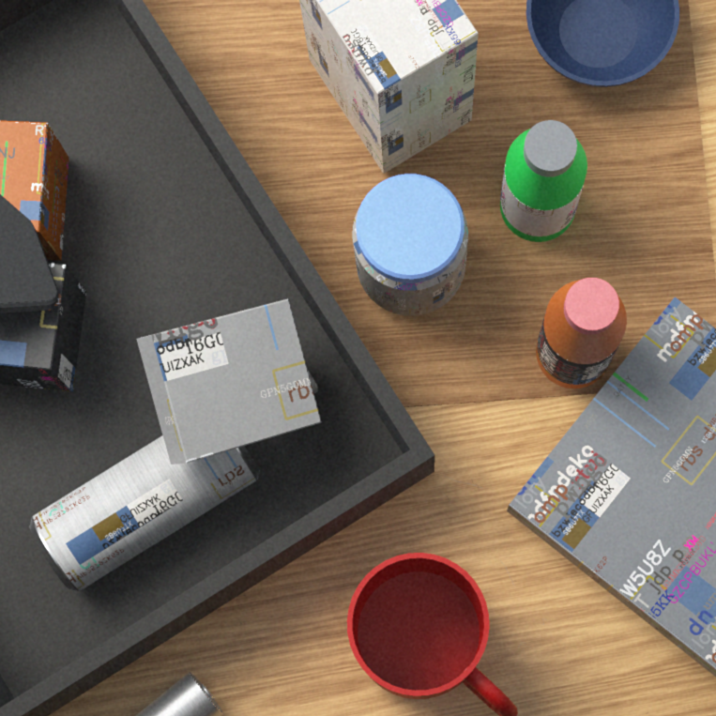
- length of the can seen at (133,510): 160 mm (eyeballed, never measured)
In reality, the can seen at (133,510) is 52 mm wide.
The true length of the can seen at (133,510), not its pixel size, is 116 mm.
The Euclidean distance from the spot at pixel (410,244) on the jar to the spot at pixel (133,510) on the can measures 226 mm.
